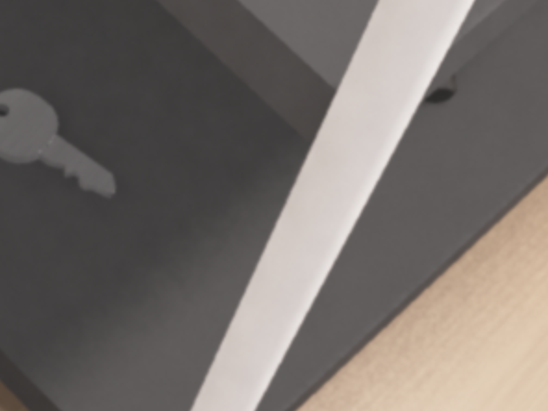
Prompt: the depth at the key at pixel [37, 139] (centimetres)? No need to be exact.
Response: 50 centimeters

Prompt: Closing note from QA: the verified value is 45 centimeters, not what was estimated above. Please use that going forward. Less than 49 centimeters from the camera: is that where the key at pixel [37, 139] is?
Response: yes

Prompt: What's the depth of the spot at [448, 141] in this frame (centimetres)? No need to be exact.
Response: 48 centimeters

